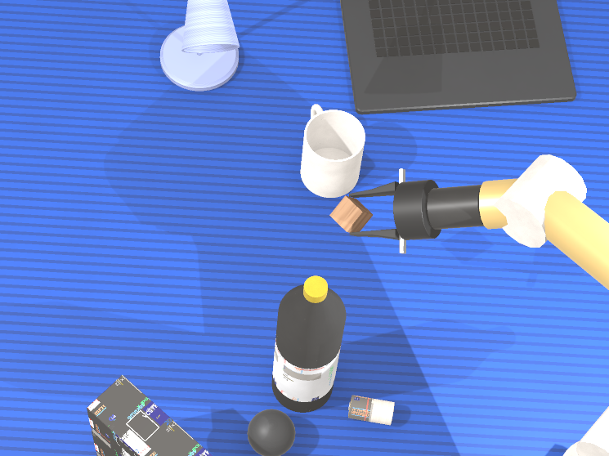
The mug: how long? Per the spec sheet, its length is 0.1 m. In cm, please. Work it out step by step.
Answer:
Physical size = 10.0 cm (from the question)
No estimate is needed, so the answer is 10.0 cm.
